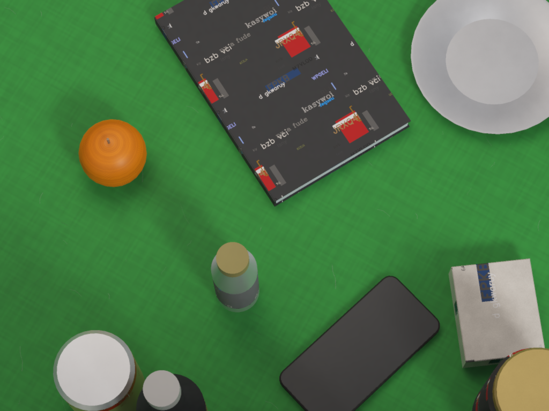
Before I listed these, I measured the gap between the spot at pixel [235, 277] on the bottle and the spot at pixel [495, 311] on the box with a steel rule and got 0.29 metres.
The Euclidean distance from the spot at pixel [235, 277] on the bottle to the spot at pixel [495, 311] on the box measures 0.29 metres.
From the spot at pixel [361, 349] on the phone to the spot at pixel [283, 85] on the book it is 0.32 metres.
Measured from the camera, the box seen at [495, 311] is 1.57 metres away.
